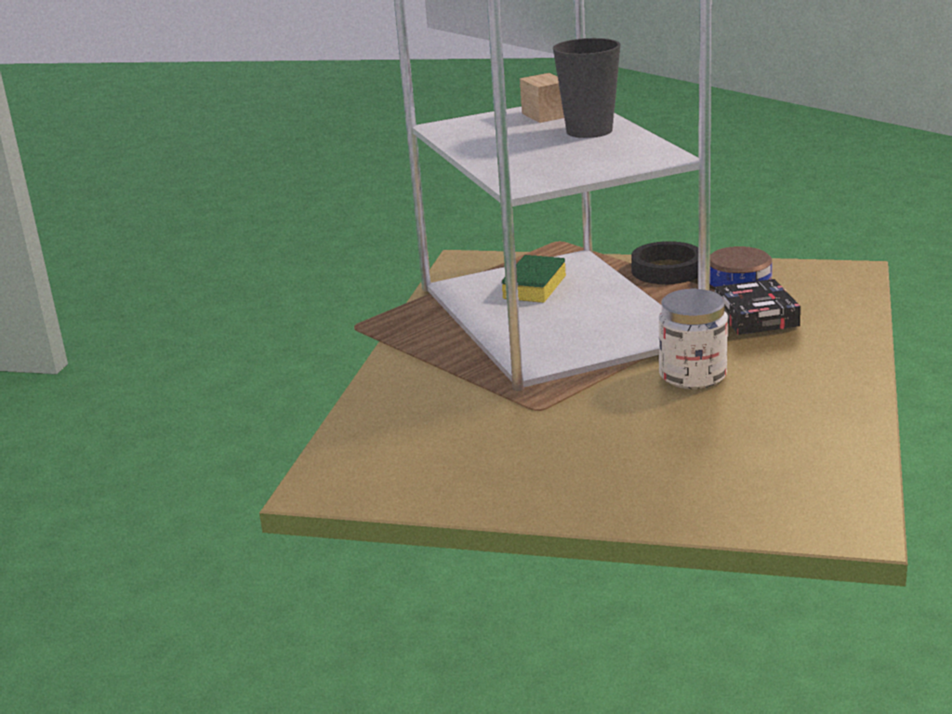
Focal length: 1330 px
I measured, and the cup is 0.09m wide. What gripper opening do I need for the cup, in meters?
0.09m

